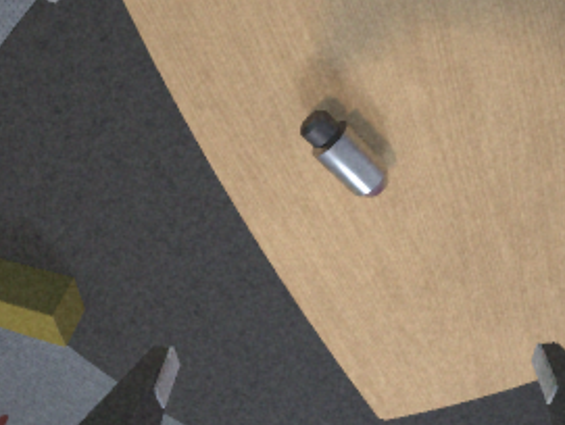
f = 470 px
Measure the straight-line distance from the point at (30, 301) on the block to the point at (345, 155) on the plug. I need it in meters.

About 0.252 m.

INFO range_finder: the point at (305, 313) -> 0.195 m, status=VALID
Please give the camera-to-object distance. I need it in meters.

It's 0.195 m away.

